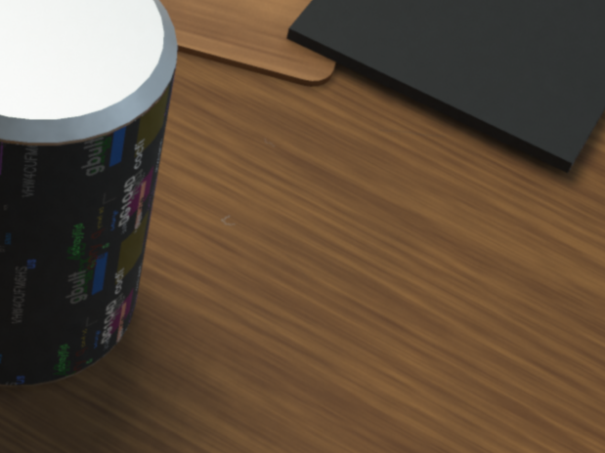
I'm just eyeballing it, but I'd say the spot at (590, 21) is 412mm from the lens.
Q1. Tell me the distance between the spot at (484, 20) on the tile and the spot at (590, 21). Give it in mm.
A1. 41

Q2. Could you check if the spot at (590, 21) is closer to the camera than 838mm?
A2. Yep

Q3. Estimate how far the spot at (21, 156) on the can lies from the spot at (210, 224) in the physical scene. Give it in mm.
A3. 137

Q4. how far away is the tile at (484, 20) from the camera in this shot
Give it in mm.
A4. 619

